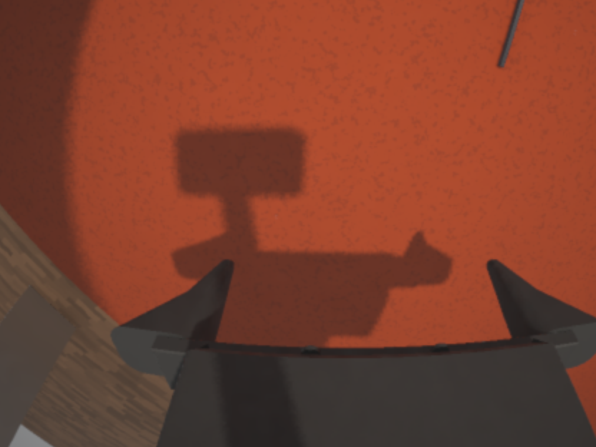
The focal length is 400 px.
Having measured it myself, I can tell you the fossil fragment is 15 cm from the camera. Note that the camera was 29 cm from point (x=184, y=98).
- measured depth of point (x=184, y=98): 29 cm
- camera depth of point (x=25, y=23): 26 cm
